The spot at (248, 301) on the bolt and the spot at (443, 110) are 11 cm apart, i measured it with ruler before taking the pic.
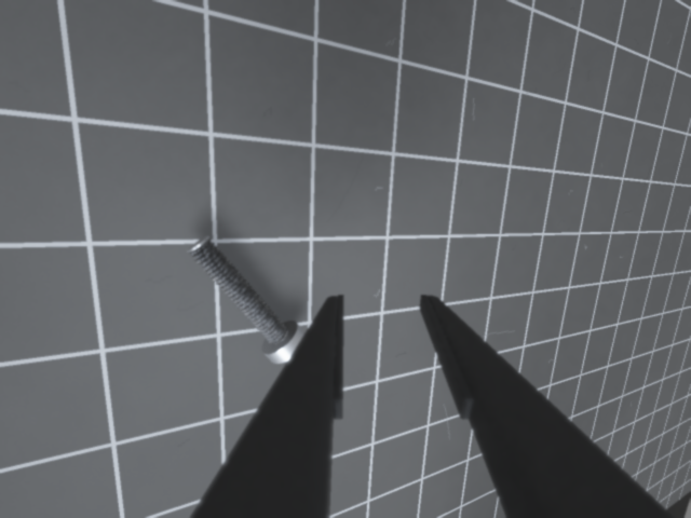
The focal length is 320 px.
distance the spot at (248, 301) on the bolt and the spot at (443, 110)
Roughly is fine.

11 cm

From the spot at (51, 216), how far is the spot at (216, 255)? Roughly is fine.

4 cm

